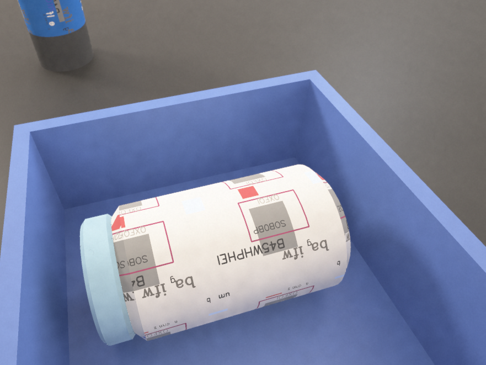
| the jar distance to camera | 18cm. |
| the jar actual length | 13cm. |
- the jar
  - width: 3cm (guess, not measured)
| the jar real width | 6cm. |
